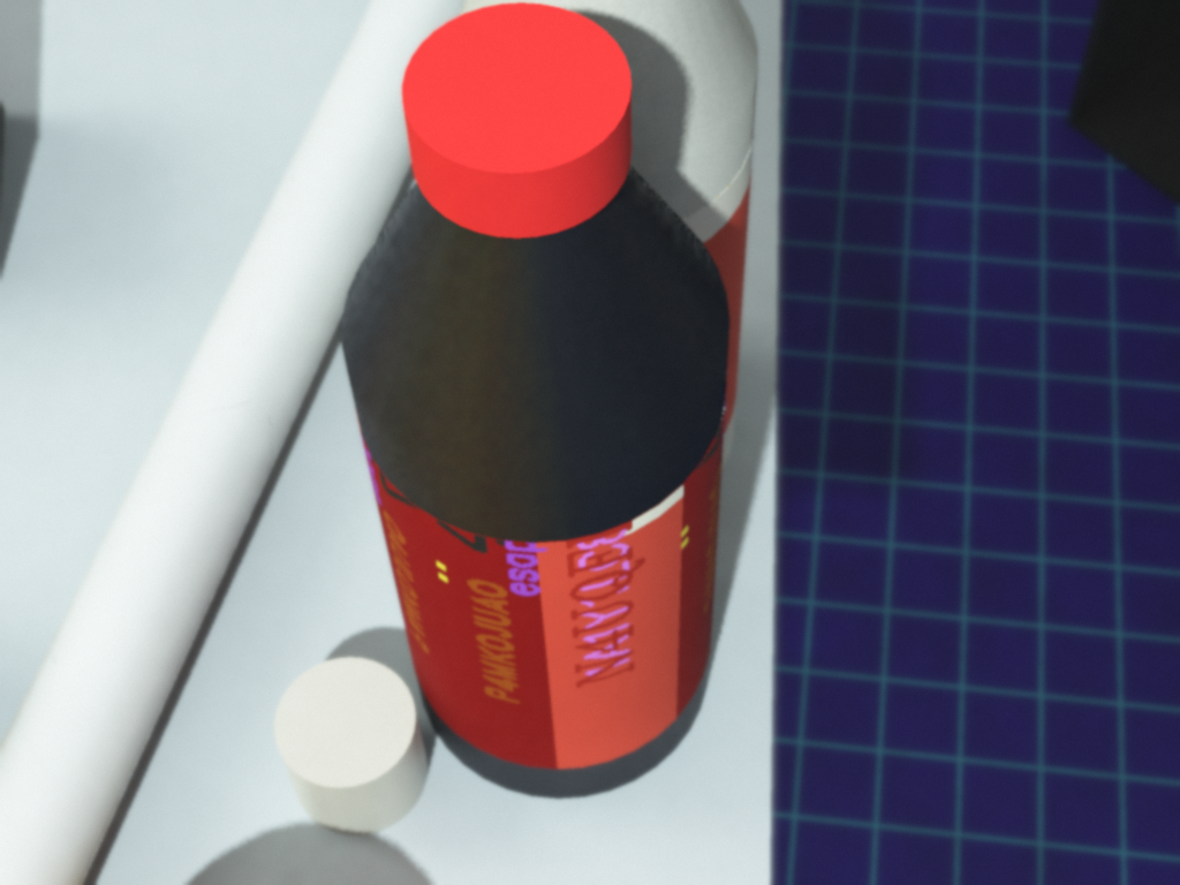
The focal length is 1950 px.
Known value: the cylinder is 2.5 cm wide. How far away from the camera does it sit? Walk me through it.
Physical size ≈ 2.5 cm (given)
Endpoints: (285, 763), (418, 730)
Apparent size = √((418 - 285)² + (763 - 730)²) = 137 px
Distance = focal length · physical size / apparent size = 1950 · 2.5 / 137 = 35.6 cm
